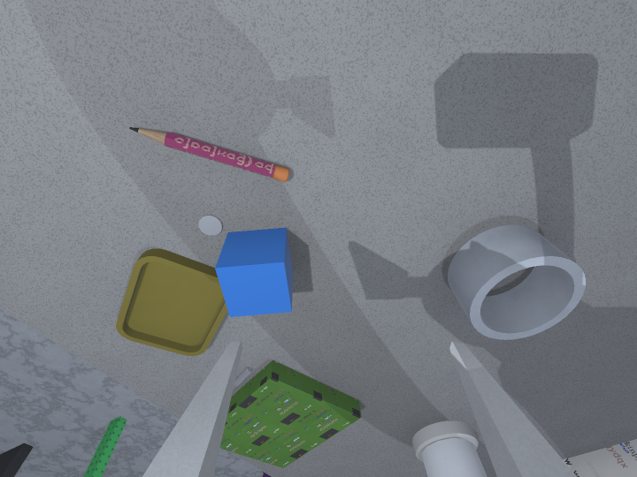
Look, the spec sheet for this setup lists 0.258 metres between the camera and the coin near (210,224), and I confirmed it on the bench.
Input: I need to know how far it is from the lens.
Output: You said it's 0.258 metres.
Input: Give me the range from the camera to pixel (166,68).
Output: Depth: 0.2 metres.
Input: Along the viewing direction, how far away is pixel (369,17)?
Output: 0.191 metres.
